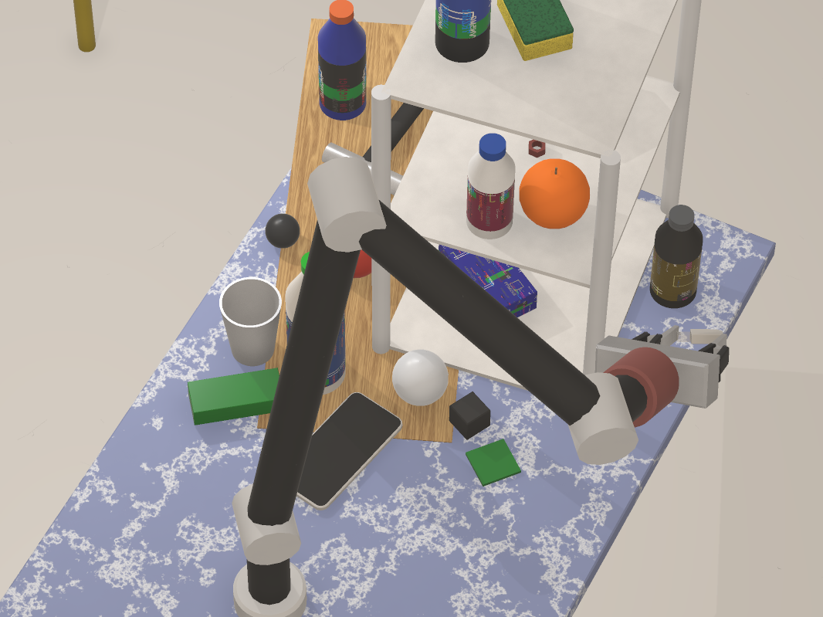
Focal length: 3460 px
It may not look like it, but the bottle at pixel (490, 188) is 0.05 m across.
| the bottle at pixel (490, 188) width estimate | 0.05 m |
